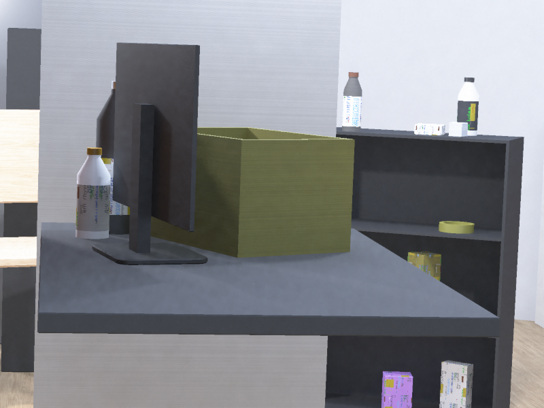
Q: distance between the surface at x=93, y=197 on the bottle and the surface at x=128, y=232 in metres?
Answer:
About 0.14 m
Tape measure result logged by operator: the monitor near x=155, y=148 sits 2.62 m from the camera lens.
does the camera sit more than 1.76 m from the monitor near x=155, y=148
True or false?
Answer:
True
